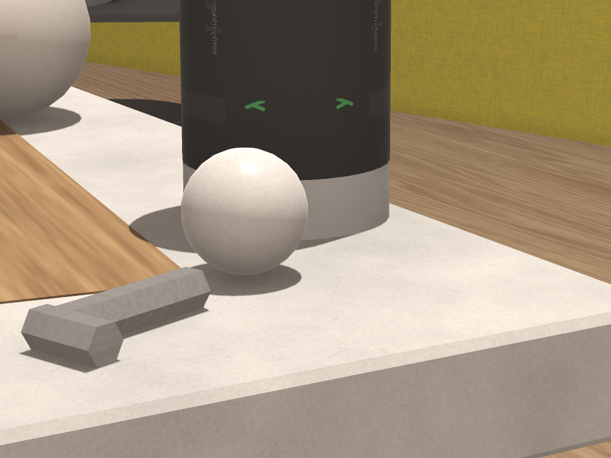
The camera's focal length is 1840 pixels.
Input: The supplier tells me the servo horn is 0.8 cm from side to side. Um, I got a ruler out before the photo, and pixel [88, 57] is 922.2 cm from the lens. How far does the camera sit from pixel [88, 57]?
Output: 922.2 cm
